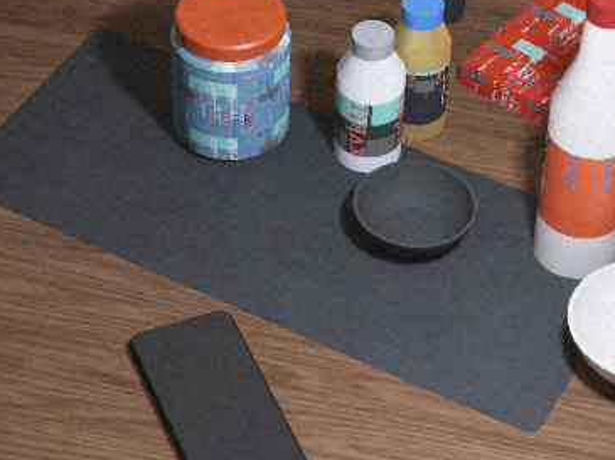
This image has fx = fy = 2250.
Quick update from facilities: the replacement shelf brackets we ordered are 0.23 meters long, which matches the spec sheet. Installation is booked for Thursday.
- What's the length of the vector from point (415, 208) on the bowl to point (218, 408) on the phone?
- 0.24 meters.
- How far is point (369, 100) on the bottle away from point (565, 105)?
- 0.17 meters.
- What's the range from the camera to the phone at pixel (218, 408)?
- 1.47 meters.
